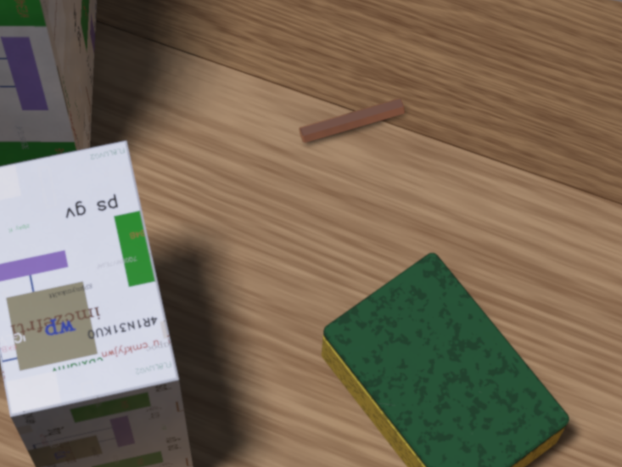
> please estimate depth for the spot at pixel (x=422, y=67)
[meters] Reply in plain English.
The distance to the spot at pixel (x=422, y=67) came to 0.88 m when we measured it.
Using the given value, 0.88m.
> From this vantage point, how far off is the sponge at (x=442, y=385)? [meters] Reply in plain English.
The depth is 0.786m.
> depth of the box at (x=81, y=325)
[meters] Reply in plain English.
The depth is 0.662m.
